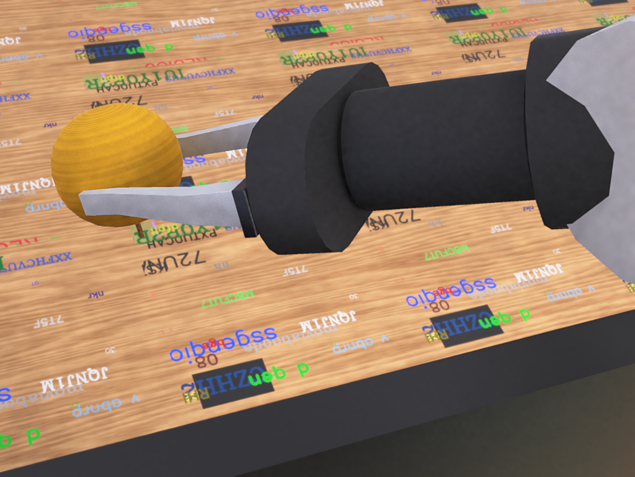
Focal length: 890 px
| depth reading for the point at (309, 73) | 175.9 centimetres |
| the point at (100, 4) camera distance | 180.9 centimetres |
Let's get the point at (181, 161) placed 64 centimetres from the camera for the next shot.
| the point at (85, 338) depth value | 129 centimetres |
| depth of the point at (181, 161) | 43.3 centimetres |
